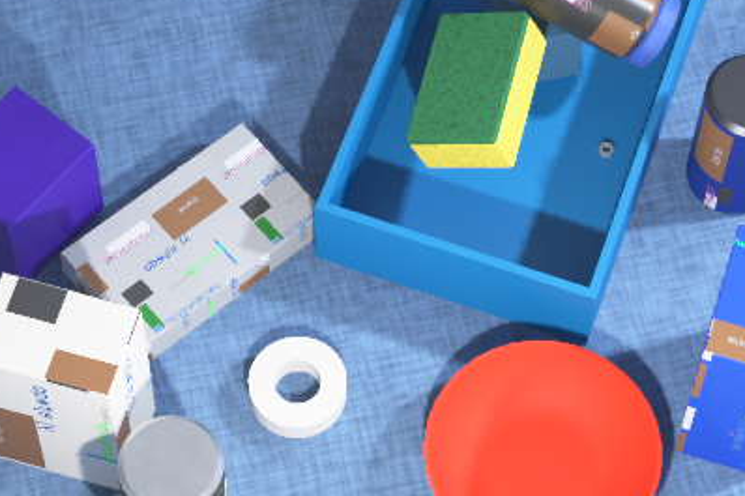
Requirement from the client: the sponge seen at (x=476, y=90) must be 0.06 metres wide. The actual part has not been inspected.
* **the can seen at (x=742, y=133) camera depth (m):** 1.81
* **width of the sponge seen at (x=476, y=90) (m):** 0.08
